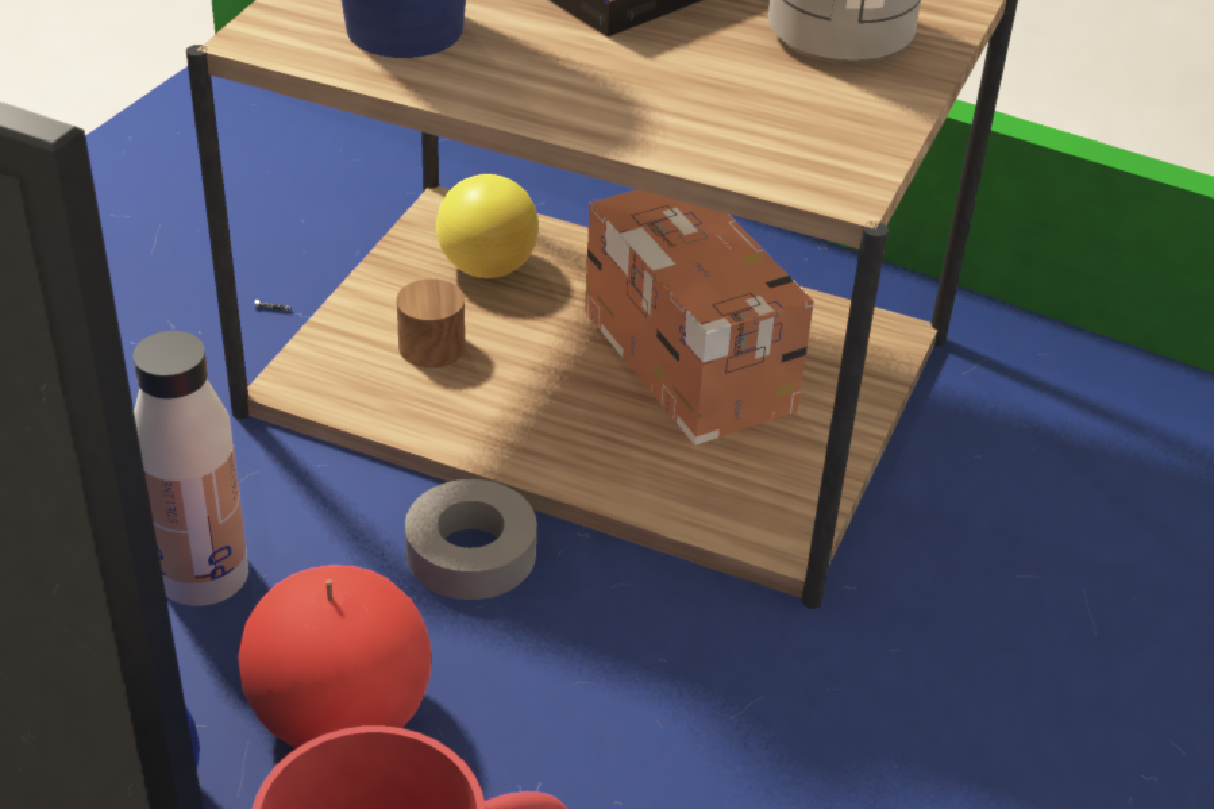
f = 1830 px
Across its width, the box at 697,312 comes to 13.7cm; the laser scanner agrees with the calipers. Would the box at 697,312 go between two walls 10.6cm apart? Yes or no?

no

